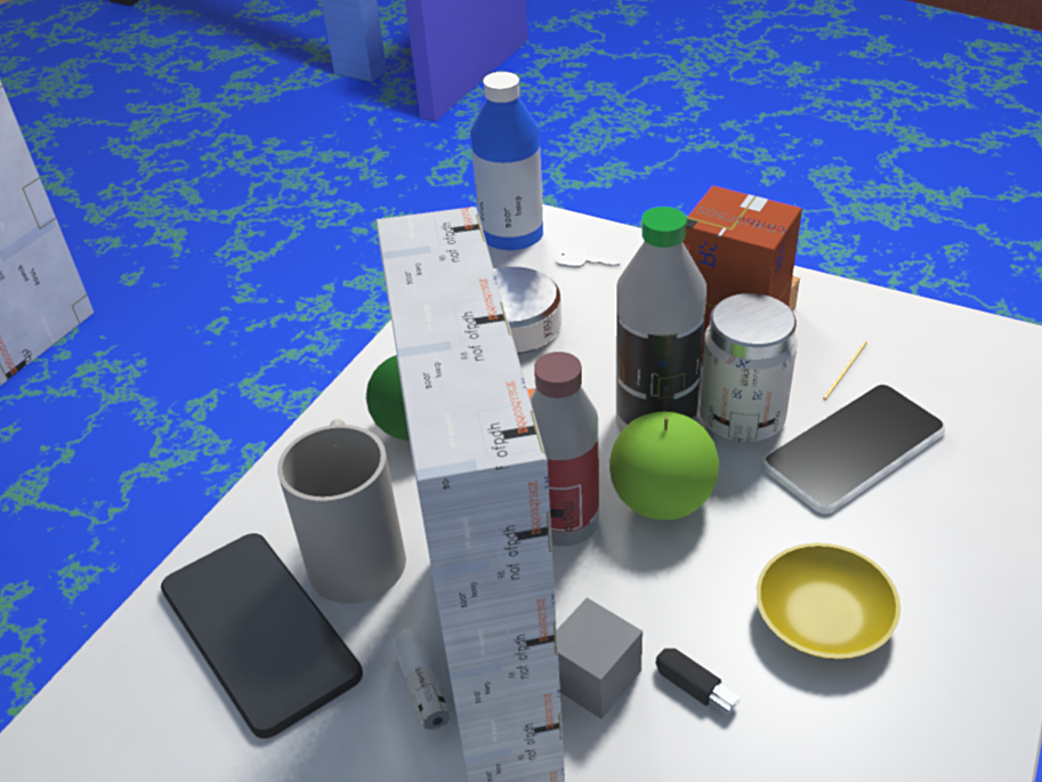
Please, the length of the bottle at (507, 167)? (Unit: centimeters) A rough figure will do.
16
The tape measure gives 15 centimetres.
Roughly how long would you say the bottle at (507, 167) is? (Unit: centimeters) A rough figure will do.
15
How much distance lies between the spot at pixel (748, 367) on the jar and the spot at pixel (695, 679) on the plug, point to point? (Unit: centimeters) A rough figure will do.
22
